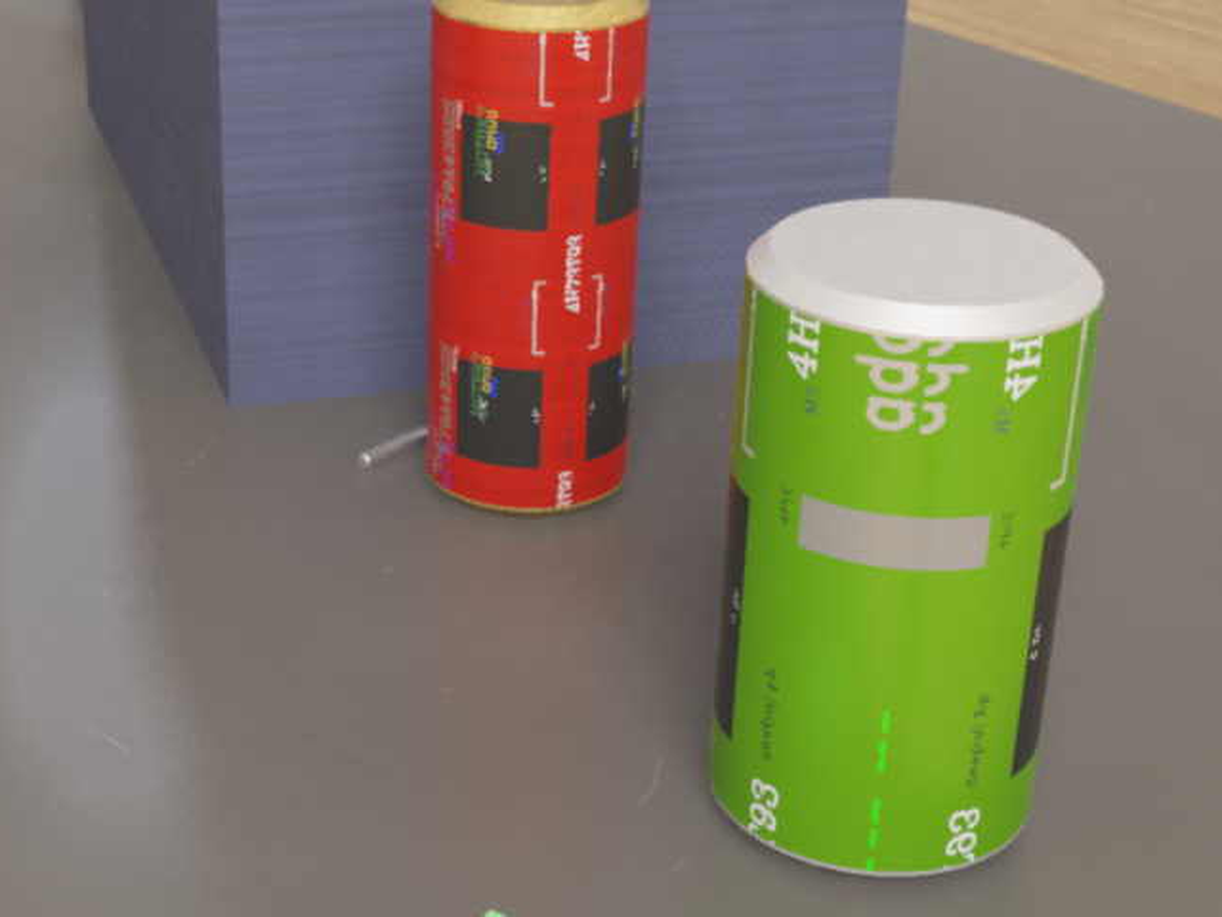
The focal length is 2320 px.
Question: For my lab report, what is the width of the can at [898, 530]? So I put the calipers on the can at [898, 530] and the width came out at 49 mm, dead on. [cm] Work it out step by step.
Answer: Actual size ~ 4.9 cm (given)
Answer: 4.9 cm
